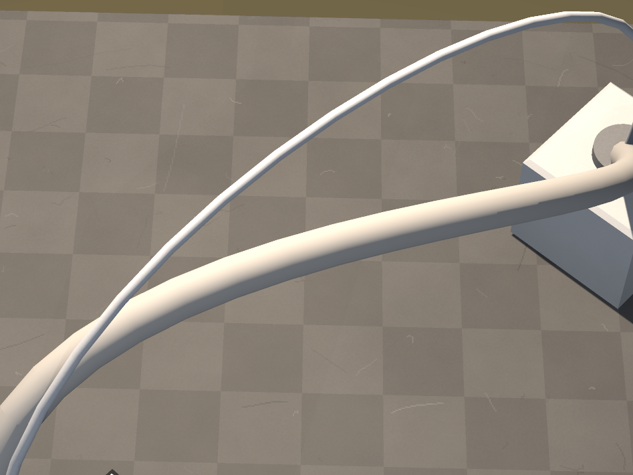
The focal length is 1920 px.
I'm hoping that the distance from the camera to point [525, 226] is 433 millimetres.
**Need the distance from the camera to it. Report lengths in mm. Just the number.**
811

